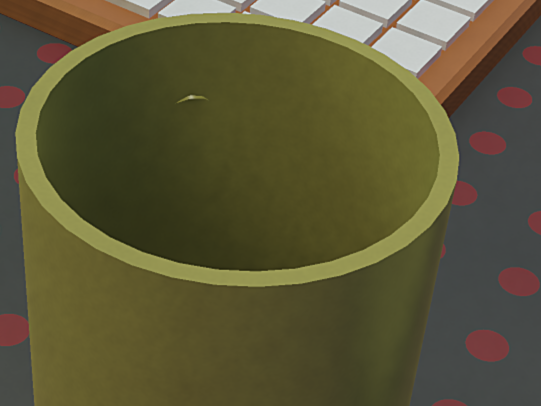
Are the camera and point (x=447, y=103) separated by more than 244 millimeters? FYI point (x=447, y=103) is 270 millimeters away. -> yes
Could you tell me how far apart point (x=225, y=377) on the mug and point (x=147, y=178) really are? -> 46 millimeters
